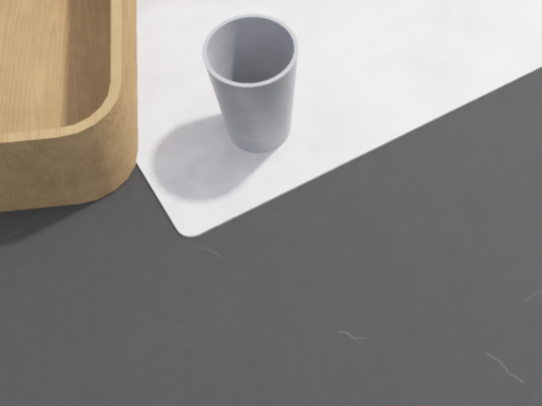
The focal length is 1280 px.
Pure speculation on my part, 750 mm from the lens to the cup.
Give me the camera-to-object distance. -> Around 971 mm.
